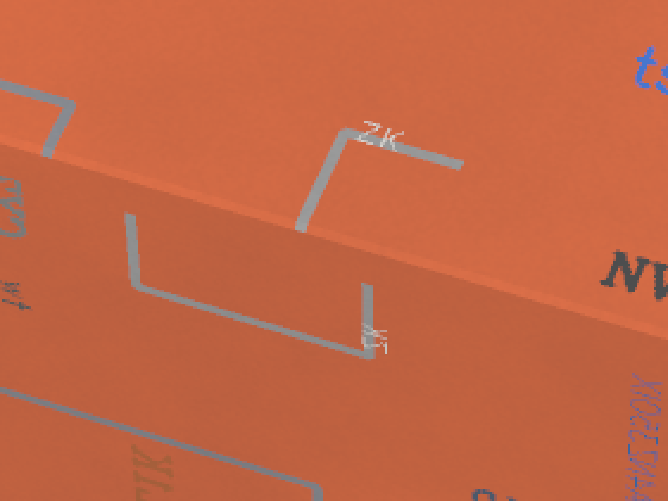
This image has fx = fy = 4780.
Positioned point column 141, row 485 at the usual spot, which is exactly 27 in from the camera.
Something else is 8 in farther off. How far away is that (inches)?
35
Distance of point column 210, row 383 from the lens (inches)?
25.9
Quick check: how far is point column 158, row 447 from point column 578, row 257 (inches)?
3.4
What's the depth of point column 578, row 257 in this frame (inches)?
24.3
